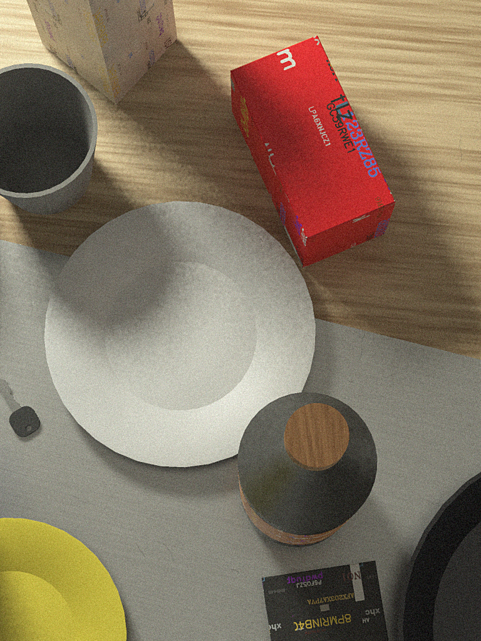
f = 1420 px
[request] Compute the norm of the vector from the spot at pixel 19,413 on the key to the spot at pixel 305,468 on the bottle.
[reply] about 34.4 cm
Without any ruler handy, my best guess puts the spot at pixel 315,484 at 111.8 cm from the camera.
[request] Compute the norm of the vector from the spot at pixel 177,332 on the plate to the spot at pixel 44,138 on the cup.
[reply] about 16.9 cm
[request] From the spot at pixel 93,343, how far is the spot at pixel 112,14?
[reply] about 22.3 cm
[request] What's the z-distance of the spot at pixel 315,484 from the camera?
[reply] about 71.9 cm
